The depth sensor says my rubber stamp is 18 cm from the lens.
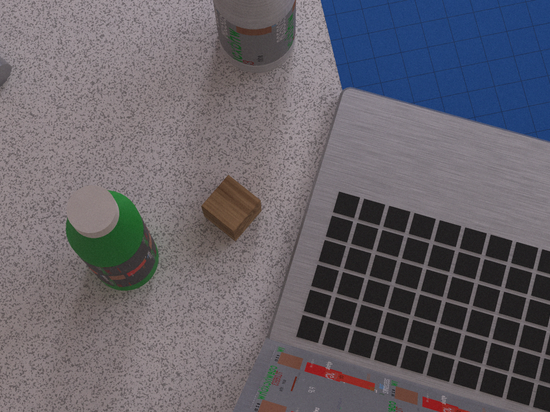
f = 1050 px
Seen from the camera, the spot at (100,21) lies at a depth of 82 cm.
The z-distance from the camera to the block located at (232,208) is 74.8 cm.
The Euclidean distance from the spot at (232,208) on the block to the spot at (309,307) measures 8.9 cm.
